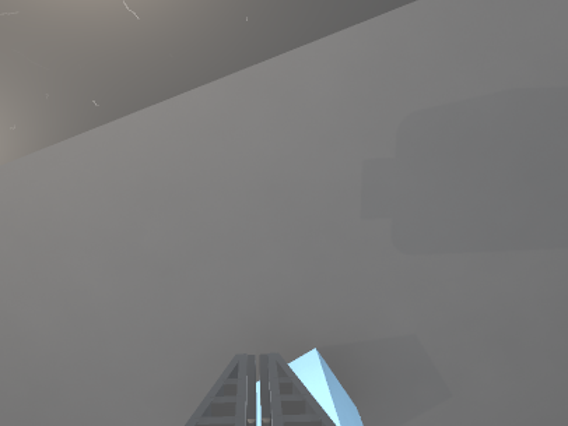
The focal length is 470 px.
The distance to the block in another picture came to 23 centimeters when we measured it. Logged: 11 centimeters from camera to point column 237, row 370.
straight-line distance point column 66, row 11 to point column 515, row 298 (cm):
24
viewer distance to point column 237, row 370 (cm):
11
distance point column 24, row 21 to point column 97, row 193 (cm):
7
